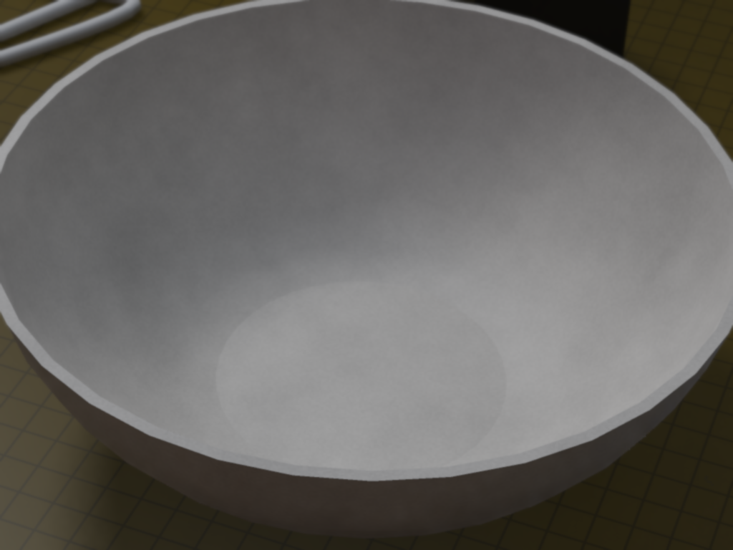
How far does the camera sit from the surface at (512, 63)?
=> 54.8 cm.
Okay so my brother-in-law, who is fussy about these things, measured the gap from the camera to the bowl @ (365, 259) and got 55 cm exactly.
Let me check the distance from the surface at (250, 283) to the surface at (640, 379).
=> 11.8 cm.
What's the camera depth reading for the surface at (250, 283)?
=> 54.1 cm.
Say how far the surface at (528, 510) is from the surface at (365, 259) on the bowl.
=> 10 cm.
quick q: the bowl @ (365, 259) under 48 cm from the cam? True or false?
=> False.
